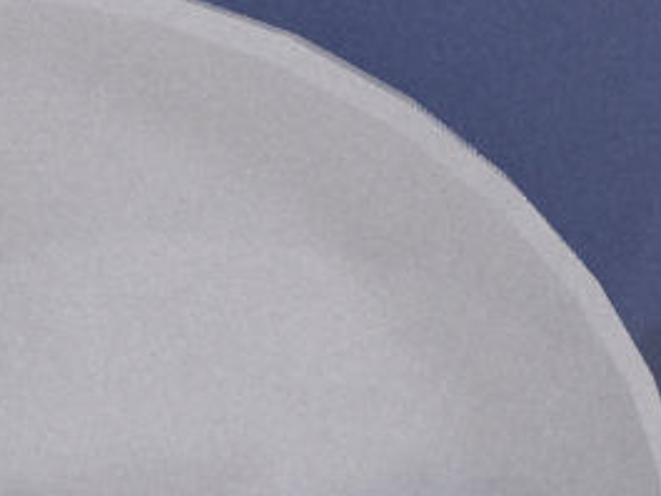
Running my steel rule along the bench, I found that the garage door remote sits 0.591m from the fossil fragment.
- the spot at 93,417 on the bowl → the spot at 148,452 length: 0.011m
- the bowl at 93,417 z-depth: 0.17m
